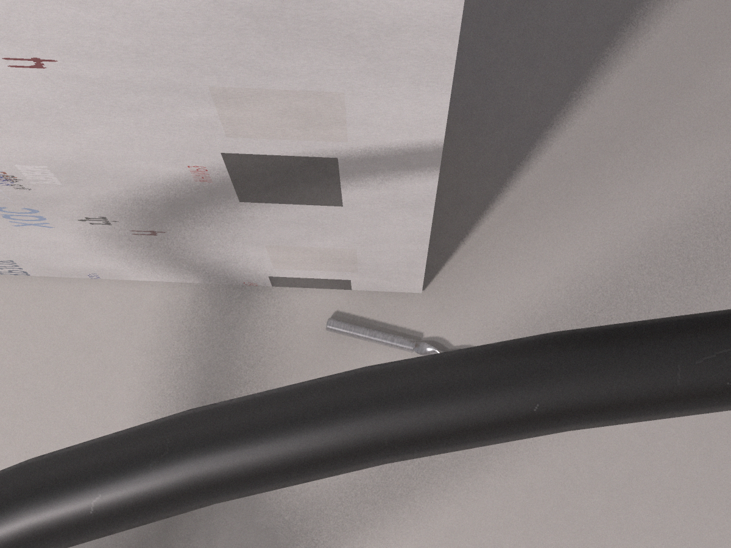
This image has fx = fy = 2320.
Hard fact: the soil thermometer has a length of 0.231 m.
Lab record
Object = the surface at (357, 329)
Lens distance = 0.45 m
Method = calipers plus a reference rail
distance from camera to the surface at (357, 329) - 0.45 m
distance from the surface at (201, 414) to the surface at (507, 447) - 0.2 m
